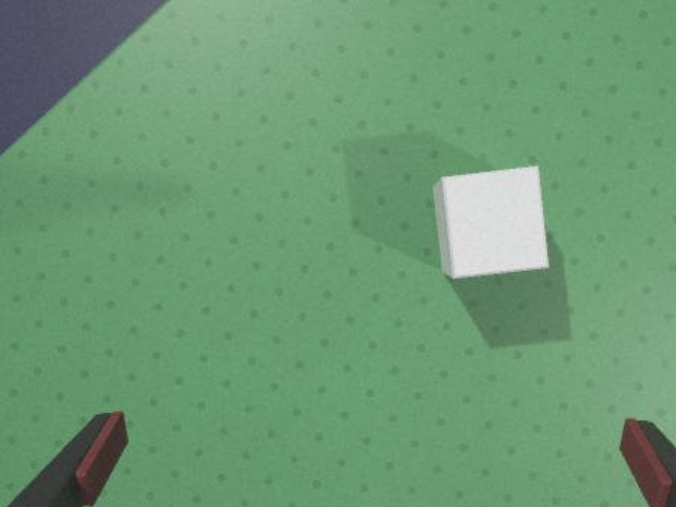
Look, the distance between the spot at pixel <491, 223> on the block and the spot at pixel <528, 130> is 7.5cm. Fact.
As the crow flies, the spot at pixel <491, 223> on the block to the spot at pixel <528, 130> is 7.5cm.
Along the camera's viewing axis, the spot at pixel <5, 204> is 32.4cm out.
